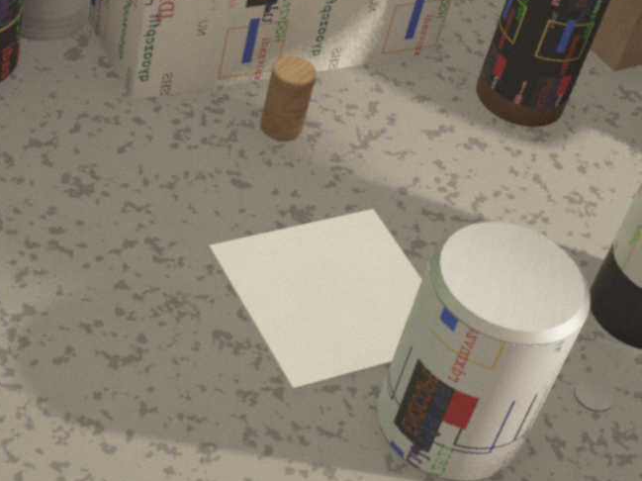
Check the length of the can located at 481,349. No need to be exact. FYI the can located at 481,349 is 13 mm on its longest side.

I think there's been a mix-up: it looks like 13 cm, not 13 mm.

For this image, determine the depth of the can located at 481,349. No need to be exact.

The depth is 65 cm.

